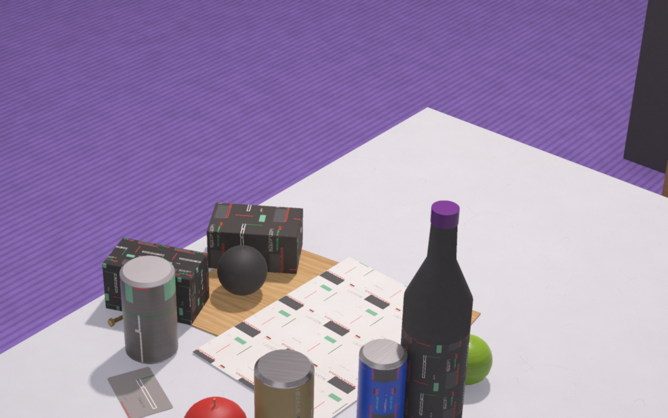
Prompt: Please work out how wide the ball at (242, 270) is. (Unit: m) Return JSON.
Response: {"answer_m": 0.07}

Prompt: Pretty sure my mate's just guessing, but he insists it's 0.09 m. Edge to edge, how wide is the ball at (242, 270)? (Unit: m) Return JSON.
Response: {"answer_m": 0.07}

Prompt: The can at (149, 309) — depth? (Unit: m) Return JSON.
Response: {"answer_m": 1.56}

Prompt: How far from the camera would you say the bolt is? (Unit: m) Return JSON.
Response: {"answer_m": 1.67}

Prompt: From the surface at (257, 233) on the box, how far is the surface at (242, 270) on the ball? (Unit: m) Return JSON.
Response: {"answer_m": 0.08}

